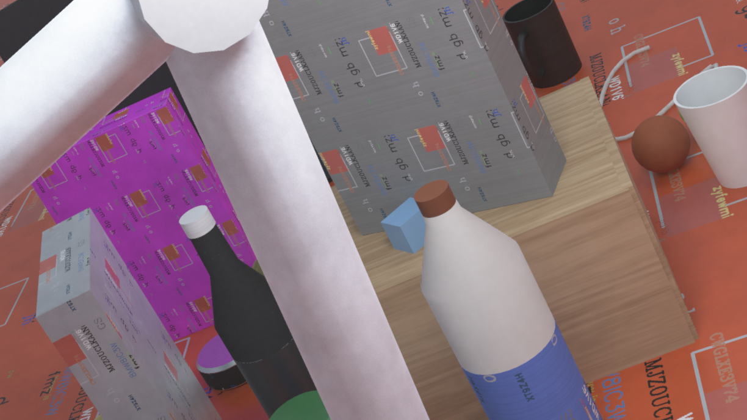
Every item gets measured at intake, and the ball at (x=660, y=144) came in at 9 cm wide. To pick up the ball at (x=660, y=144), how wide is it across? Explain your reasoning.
True size = 9.0 cm (as stated)
Answer: 9.0 cm
